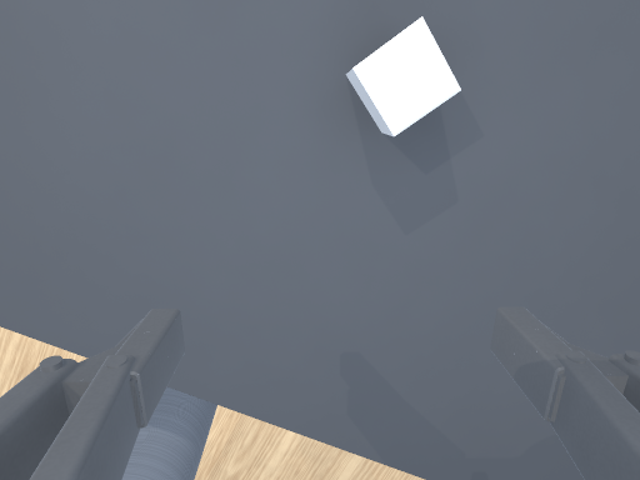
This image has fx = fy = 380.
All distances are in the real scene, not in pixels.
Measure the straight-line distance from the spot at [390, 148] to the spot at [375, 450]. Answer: Around 21 cm
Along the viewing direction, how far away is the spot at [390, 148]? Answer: Around 20 cm
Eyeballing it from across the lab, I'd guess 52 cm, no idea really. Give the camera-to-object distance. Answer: Around 20 cm
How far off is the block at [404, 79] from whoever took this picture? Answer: Around 16 cm
